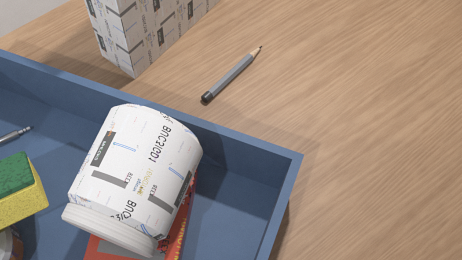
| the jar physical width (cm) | 8.3 |
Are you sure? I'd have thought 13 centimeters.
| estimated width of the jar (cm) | 8.3 |
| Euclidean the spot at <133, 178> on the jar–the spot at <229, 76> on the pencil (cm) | 23.4 |
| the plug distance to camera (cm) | 46.4 |
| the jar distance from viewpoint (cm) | 31.2 |
